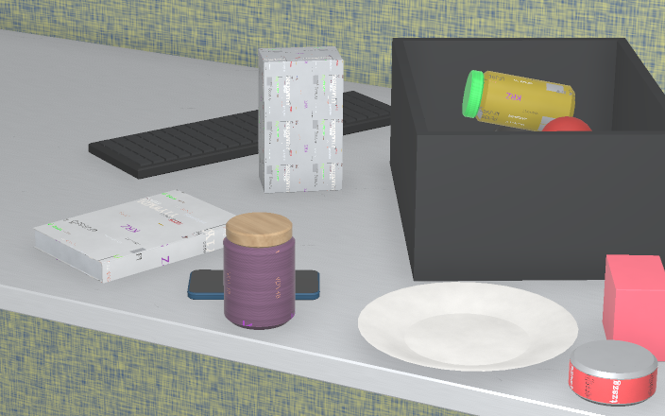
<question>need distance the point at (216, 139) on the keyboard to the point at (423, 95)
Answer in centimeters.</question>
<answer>29</answer>
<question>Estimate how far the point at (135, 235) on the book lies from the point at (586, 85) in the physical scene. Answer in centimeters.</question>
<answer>64</answer>
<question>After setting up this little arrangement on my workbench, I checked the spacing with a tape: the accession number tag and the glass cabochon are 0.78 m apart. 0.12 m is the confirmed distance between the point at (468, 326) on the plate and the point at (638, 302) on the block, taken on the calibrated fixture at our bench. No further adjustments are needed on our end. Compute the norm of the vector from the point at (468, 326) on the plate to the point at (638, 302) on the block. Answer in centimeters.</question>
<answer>12</answer>
